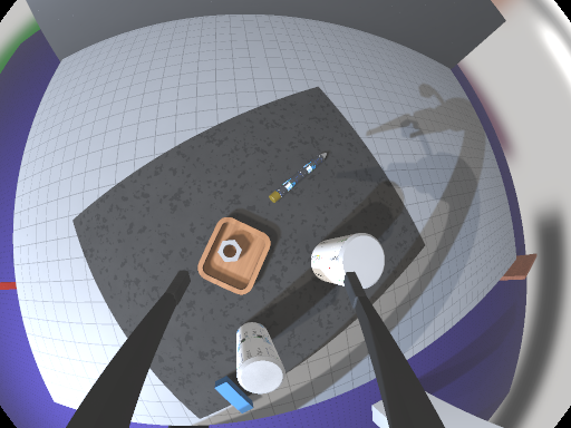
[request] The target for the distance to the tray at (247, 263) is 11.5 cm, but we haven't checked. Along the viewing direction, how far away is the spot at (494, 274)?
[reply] ~49.1 cm.
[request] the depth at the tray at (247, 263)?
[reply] ~32.8 cm.
